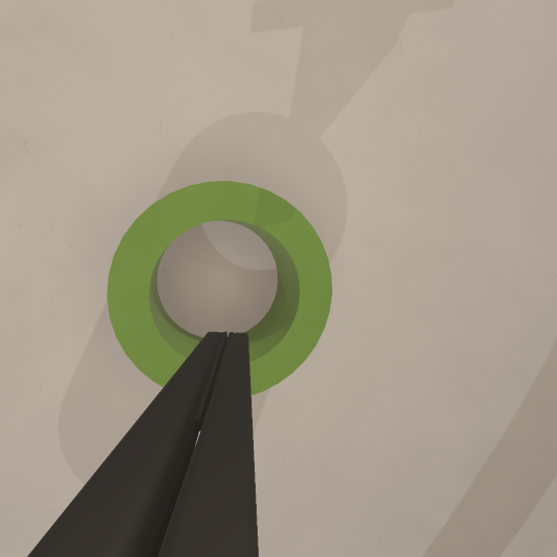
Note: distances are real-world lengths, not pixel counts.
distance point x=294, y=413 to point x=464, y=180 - 208 mm
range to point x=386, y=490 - 283 mm
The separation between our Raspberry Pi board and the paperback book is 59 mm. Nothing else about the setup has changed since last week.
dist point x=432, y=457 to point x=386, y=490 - 46 mm
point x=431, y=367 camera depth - 277 mm
